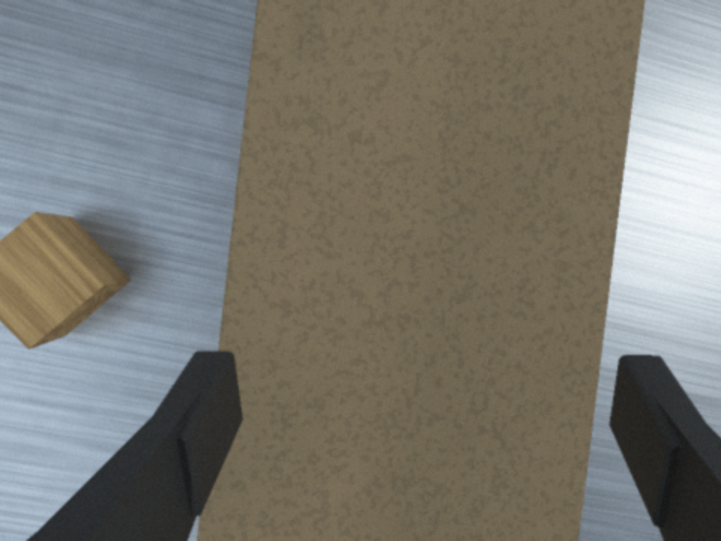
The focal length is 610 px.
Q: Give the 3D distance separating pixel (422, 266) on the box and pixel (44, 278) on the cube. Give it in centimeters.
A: 11 centimeters
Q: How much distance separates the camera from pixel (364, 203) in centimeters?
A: 17.2 centimeters
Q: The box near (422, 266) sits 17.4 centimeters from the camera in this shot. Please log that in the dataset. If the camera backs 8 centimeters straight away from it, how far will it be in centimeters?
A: 25.4 centimeters
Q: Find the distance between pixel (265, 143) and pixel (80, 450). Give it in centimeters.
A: 12.5 centimeters
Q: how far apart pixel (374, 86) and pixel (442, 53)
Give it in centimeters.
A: 2.2 centimeters
